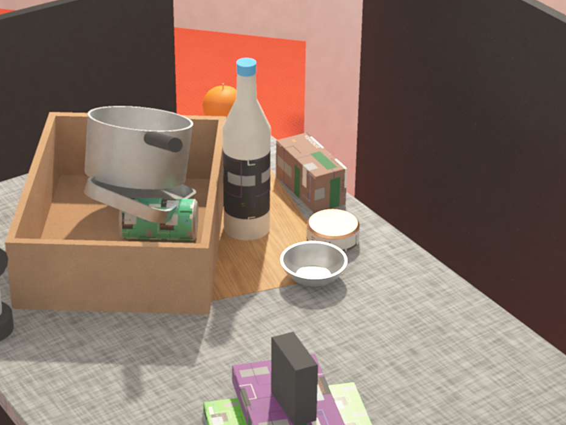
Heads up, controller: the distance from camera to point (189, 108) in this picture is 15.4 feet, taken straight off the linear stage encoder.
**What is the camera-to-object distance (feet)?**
15.4 feet

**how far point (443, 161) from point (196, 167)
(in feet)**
1.7 feet

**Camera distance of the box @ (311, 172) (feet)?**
8.1 feet

